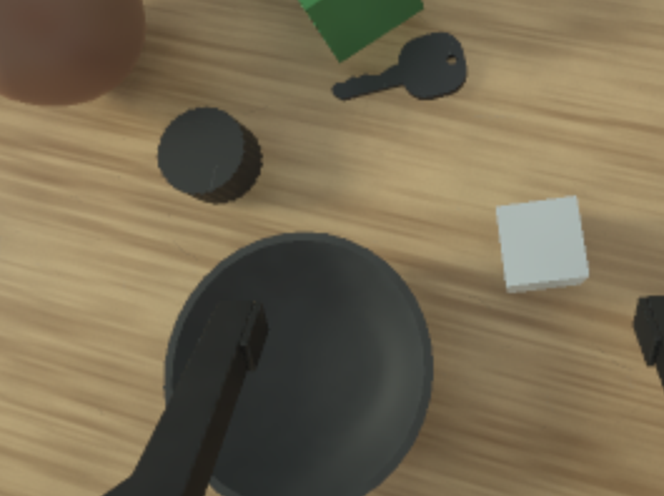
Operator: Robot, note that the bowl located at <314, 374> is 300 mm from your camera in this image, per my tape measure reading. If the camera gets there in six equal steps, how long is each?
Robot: 50 mm
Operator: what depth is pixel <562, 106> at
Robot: 289 mm
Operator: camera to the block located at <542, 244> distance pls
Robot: 249 mm
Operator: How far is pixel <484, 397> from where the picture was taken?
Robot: 279 mm
